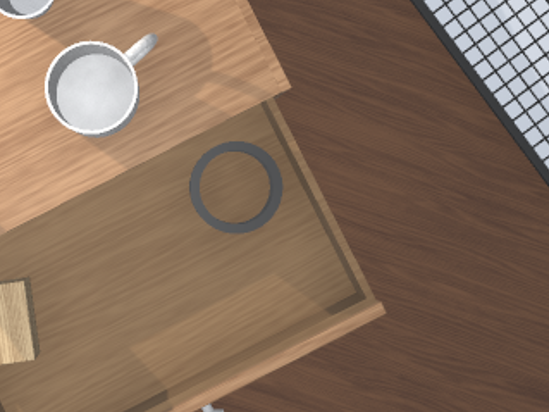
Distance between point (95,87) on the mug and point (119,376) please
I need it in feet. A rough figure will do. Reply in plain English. Around 1 foot, point to point.
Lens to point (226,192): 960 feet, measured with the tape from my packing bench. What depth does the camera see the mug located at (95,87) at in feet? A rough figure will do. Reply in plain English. The depth is 4 feet.
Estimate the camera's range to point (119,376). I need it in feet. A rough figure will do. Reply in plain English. 5 feet from the camera.
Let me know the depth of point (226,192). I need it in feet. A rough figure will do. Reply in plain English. Roughly 5 feet. The 960 feet figure must have the wrong number or unit.
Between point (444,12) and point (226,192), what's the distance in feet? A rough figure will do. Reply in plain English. ~1 foot
